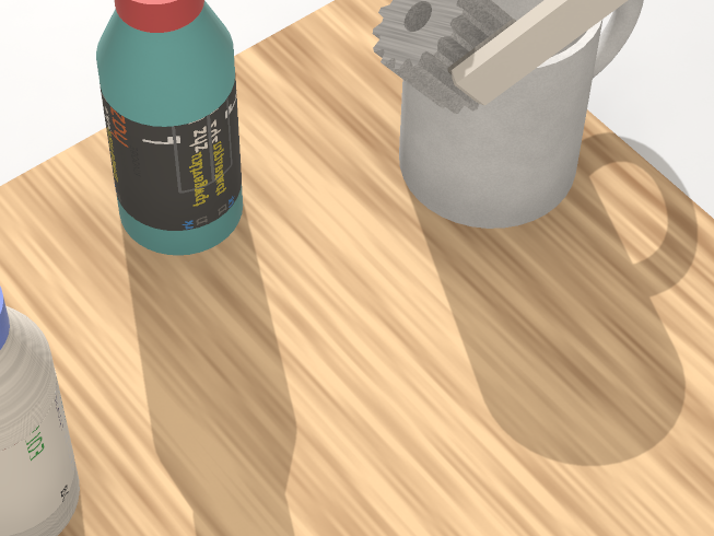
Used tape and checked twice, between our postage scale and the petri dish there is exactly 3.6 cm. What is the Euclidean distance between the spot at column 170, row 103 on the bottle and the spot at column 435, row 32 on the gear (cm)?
19.9 cm
